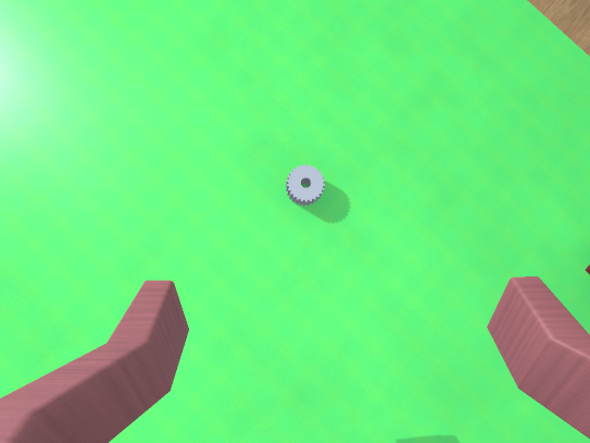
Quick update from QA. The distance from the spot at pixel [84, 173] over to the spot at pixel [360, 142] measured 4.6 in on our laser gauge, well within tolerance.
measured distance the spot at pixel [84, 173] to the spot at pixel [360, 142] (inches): 4.6
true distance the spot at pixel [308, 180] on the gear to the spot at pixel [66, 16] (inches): 5
